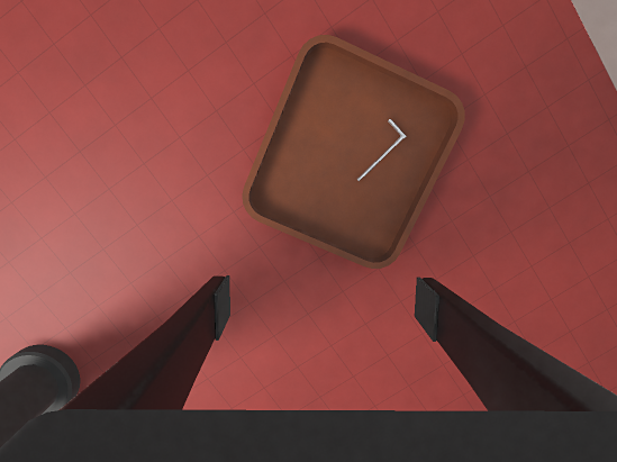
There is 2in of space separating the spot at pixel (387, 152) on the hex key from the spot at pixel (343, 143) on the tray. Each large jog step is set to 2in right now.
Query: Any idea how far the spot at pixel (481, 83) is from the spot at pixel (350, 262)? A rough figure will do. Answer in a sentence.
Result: Taking depth into account, the spot at pixel (481, 83) and the spot at pixel (350, 262) are 10in apart.
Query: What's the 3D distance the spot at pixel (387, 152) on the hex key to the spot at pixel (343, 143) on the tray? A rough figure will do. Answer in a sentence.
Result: A straight line from the spot at pixel (387, 152) on the hex key to the spot at pixel (343, 143) on the tray would be 2in long.
